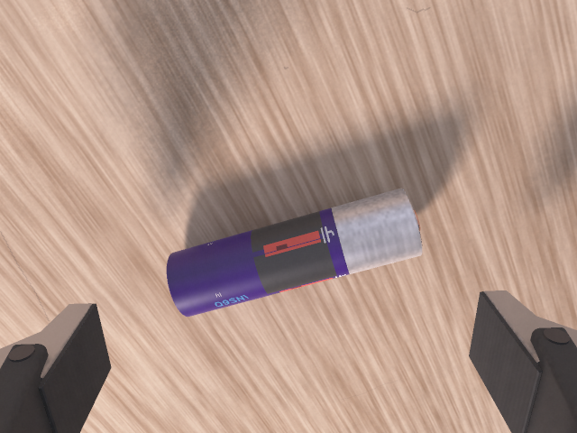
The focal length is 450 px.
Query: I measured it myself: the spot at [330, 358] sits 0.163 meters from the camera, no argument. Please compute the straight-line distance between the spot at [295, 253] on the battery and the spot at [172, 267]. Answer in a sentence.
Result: A string stretched from the spot at [295, 253] on the battery to the spot at [172, 267] would measure 0.036 meters.
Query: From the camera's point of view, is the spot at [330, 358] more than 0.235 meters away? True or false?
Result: false
